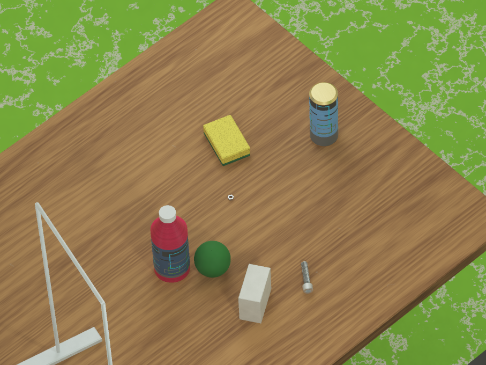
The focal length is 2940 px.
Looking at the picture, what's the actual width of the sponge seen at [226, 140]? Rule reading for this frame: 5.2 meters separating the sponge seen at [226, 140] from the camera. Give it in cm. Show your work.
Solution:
Depth = 520.0 cm, as given
Edges: (213, 148), (240, 132)
Apparent size = sqrt((240 - 213)^2 + (148 - 132)^2) = 31 px
True size = depth * apparent size / focal length = 520.0 * 31 / 2940 = 5.5 cm
